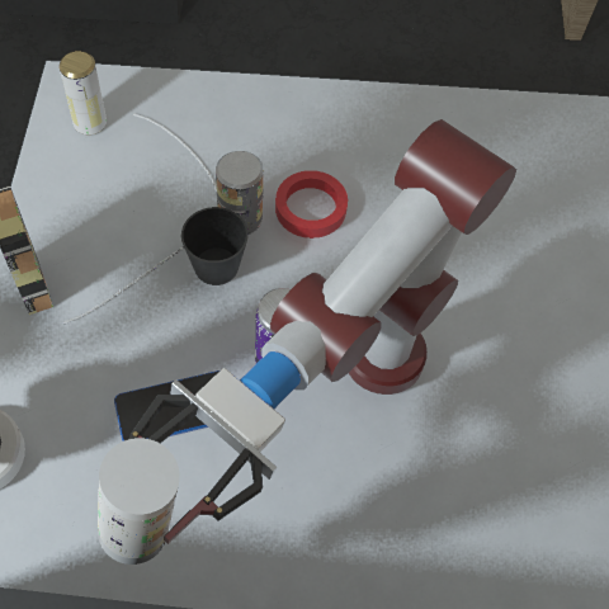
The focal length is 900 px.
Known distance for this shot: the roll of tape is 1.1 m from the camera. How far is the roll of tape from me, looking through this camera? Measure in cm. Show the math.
Depth ≈ 110.0 cm (as stated)
No estimate is needed, so the answer is 110.0 cm.
